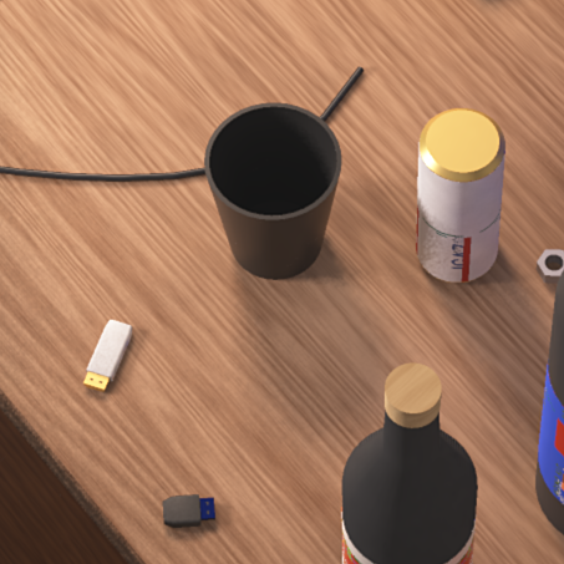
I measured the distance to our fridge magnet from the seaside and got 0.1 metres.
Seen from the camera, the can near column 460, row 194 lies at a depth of 2 metres.
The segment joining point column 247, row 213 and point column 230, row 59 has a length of 0.2 metres.
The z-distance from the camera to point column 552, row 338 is 1.9 metres.
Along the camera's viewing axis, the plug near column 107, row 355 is 2.1 metres out.
